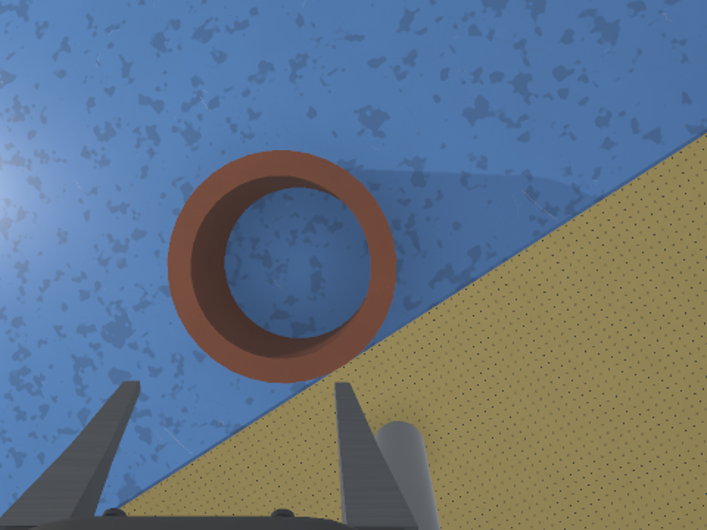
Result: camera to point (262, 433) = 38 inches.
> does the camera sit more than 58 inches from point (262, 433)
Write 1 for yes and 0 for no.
0
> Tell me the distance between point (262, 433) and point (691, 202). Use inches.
33
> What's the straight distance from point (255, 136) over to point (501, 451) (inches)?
33
